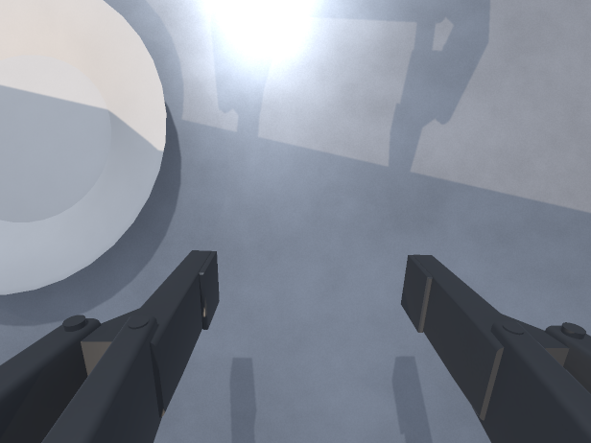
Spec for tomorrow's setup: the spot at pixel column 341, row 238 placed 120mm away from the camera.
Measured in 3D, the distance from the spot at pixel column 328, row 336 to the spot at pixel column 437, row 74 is 166mm.
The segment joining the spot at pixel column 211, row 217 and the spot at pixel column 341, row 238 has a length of 76mm.
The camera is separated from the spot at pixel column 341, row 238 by 178mm.
